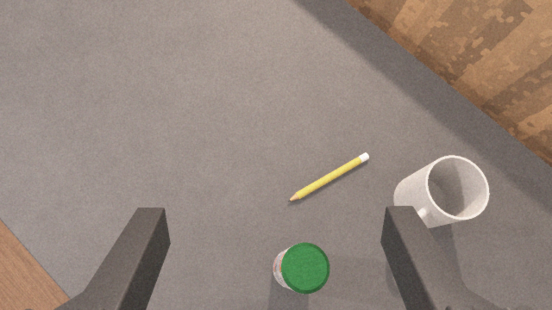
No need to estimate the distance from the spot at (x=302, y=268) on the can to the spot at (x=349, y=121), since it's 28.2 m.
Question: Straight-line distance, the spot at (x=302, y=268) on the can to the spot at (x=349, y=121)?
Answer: That 28.2 m doesn't fit this picture. I'd estimate 28.2cm.

